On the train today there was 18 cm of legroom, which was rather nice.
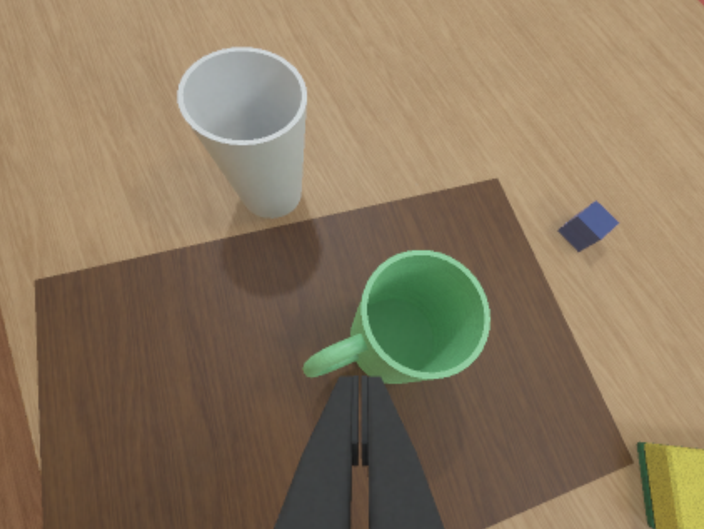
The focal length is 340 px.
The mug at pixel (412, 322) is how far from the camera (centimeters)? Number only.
26.8
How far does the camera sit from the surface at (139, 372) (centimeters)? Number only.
24.7
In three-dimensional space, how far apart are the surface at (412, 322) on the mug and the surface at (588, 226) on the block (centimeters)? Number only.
17.5
